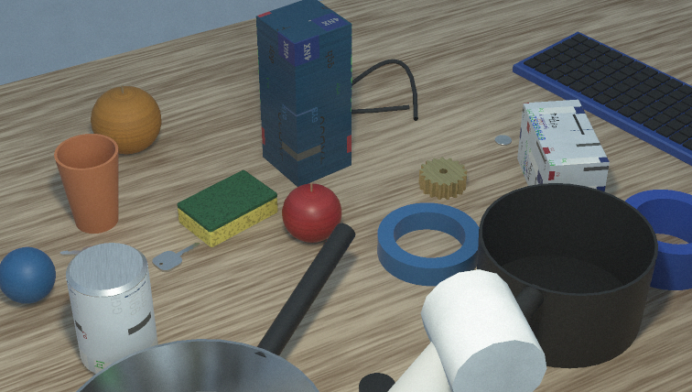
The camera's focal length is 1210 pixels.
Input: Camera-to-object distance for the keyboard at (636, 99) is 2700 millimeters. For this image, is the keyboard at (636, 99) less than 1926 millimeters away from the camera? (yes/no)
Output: No.
